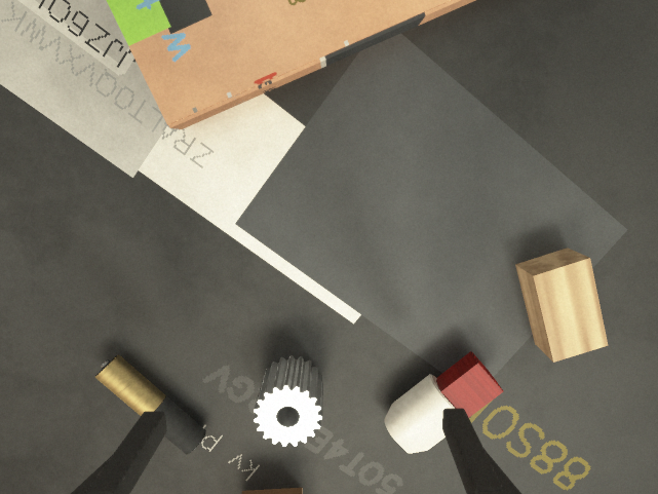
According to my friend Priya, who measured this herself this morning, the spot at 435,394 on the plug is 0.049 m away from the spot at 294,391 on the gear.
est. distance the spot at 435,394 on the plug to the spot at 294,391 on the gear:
0.049 m
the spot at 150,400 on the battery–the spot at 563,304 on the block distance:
0.144 m
